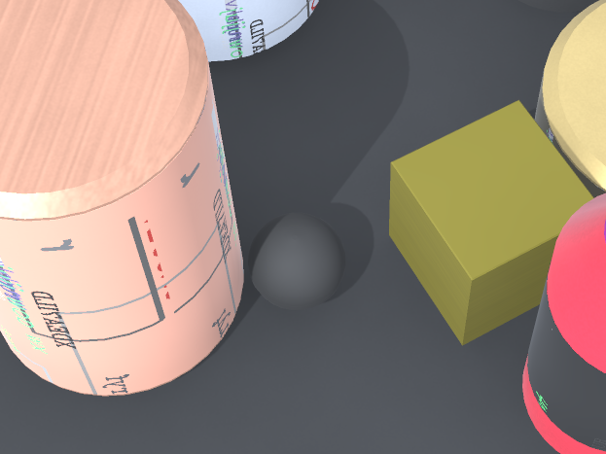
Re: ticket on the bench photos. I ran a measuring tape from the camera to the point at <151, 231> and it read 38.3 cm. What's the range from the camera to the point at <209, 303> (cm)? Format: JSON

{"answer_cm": 44.6}

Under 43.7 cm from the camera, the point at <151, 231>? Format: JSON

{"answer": true}

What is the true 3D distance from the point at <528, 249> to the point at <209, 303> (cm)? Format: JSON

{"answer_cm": 10.7}

